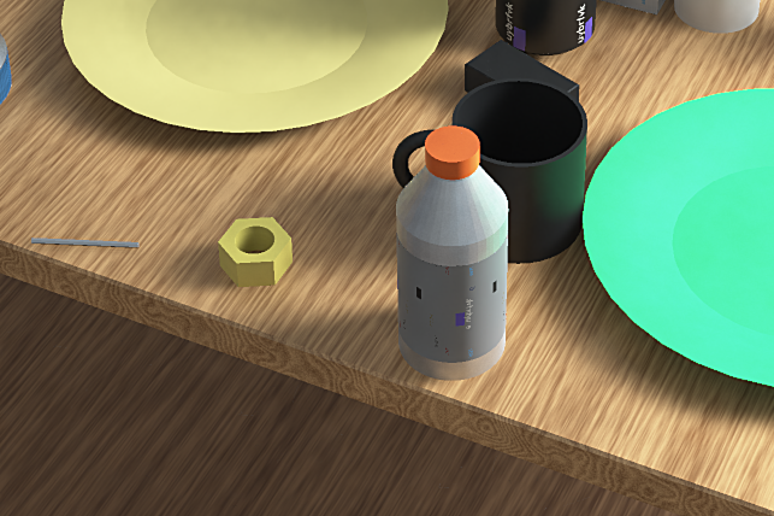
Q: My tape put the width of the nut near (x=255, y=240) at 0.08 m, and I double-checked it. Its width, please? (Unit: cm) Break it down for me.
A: Actual size = 8.0 cm (from the question)
No estimate is needed, so the answer is 8.0 cm.
